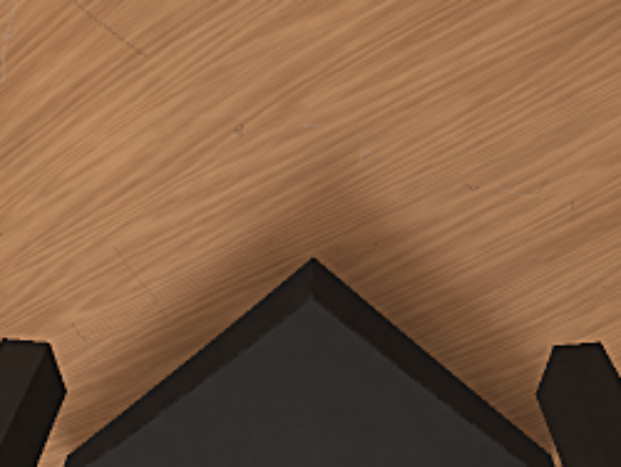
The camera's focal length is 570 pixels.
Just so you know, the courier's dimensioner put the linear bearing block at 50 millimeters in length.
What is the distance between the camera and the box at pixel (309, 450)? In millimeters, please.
217 millimeters.
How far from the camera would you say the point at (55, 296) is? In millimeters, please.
213 millimeters.
